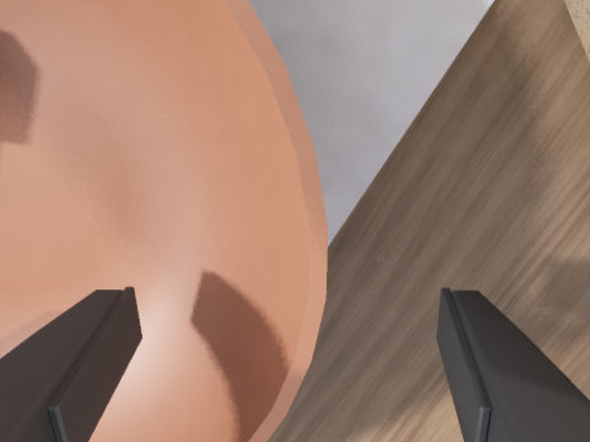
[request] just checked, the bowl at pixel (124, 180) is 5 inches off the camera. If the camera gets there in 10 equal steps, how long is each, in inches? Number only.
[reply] 0.5
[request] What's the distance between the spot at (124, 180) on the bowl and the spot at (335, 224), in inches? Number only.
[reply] 2
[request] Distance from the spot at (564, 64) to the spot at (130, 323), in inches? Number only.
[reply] 4.3
